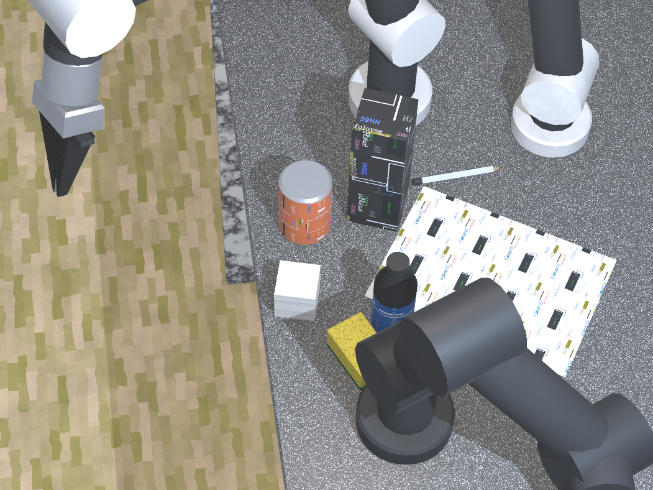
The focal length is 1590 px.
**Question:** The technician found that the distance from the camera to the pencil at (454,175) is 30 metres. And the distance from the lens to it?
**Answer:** It looks closer to 2.32 metres, so I'd double-check that 30 metres.

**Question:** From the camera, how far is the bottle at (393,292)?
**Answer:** 2.06 metres.

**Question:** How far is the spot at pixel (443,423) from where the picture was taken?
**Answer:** 2.06 metres.

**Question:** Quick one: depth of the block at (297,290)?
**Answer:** 2.15 metres.

